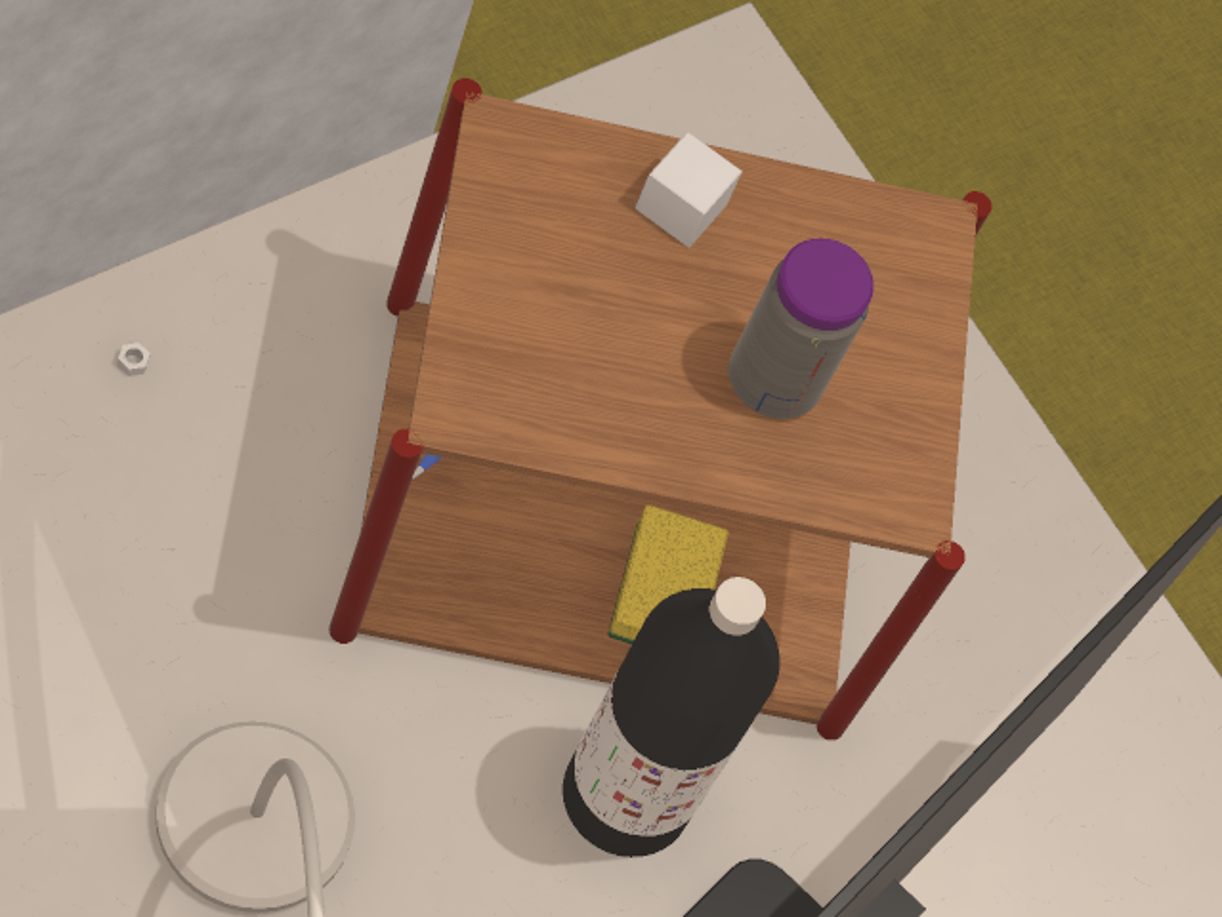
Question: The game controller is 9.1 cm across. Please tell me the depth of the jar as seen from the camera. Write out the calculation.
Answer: Real size ≈ 6.0 cm
Opposite edges: (756, 305), (847, 351)
Size in the image = √((847 - 756)² + (351 - 305)²) = 102 px
Focal length ≈ 3360 px
Distance = focal length · real size / size in the image = 3360 · 6.0 / 102 = 197.6 cm
